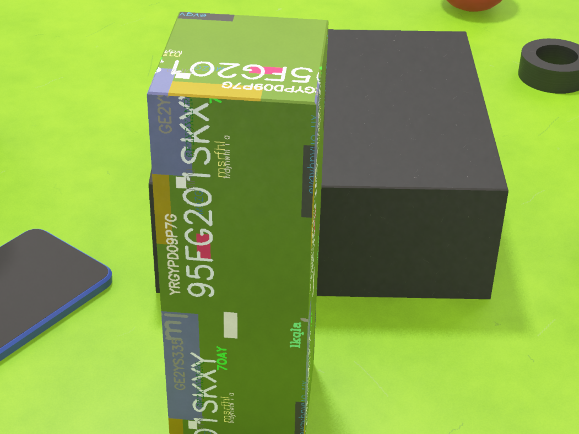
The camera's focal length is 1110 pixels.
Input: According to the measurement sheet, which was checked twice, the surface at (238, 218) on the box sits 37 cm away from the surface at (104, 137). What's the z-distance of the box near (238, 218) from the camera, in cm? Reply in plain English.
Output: The depth is 49 cm.
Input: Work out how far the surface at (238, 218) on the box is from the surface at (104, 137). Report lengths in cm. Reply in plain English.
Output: 37 cm
